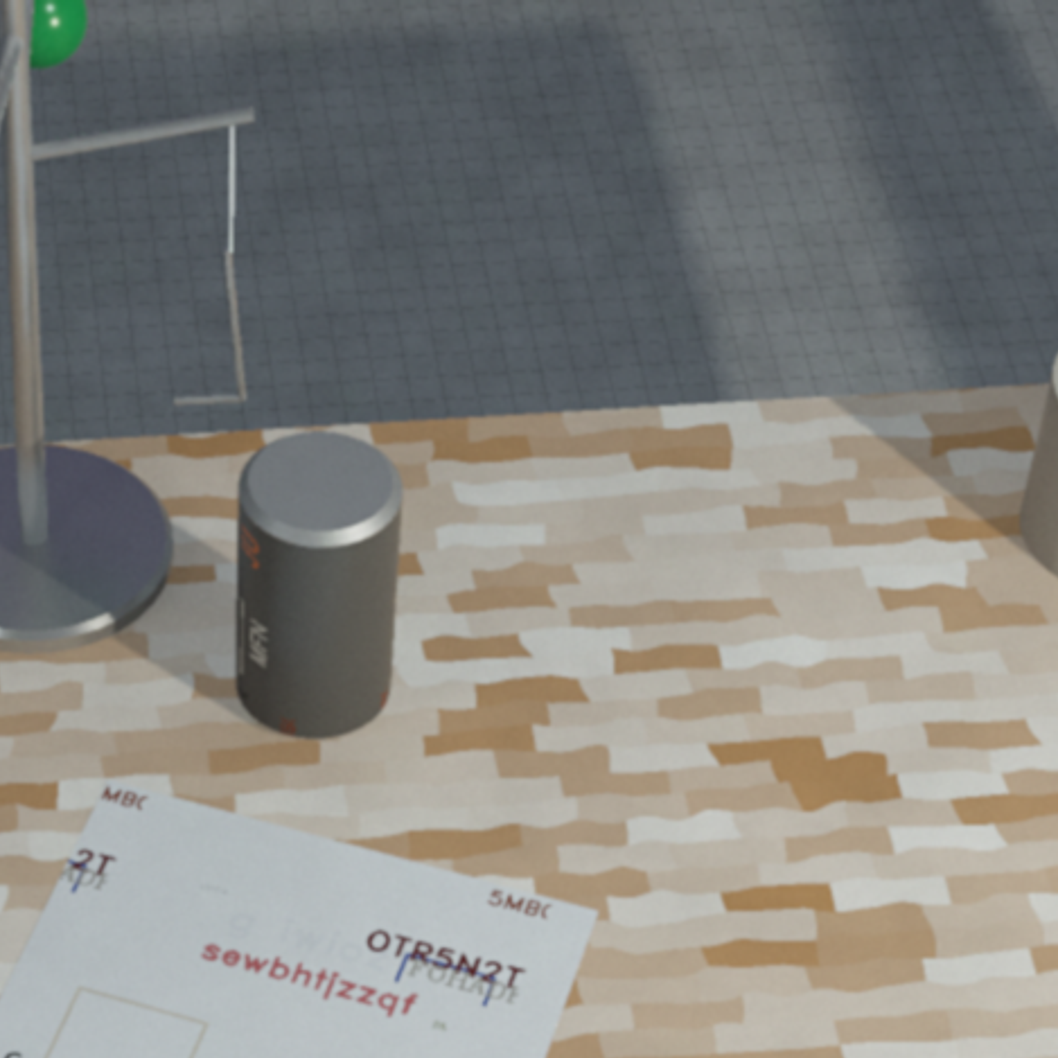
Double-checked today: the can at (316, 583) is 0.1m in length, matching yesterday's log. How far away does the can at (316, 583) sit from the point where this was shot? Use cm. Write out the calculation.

Actual span: about 10.0 cm (given)
Endpoints: (316, 739), (321, 432)
Span in the image = sqrt((321 - 316)^2 + (739 - 432)^2) = 307 px
Focal length: about 3670 px
Depth = focal length * actual span / span in the image = 3670 * 10.0 / 307 = 119.5 cm
